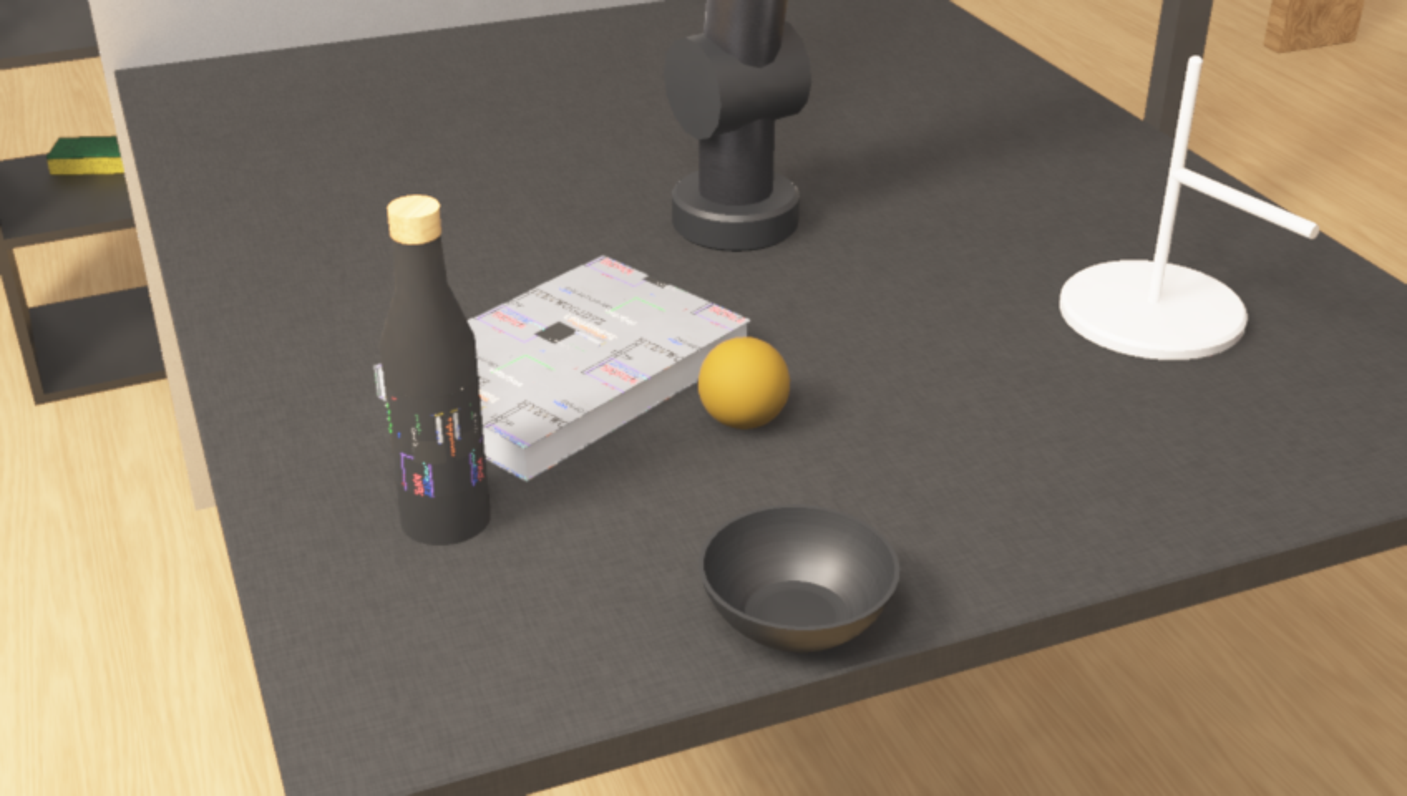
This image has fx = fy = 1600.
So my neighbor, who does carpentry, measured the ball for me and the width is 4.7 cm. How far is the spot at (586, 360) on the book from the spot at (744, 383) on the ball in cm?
10.1 cm
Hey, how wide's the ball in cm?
4.7 cm
